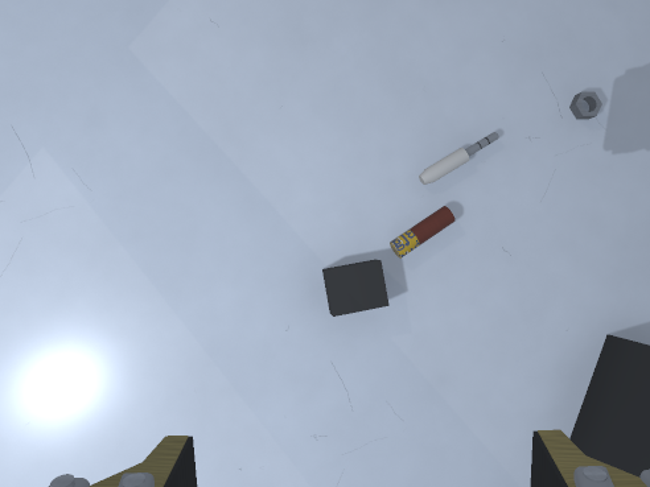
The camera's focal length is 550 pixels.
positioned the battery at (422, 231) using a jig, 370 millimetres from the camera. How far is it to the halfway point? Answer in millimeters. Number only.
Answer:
185
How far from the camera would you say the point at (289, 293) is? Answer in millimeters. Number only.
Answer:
375
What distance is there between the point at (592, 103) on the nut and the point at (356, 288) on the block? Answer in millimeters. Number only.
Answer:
222
